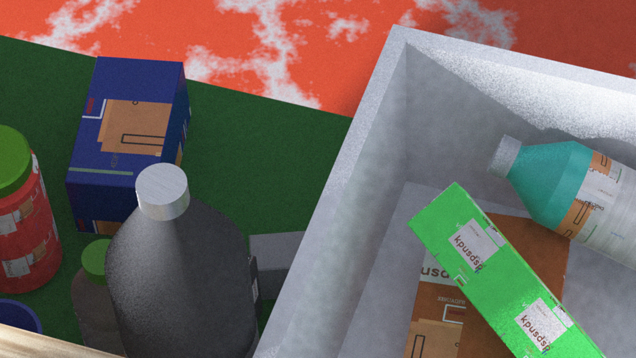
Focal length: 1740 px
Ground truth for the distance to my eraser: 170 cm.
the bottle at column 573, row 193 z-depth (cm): 121.2
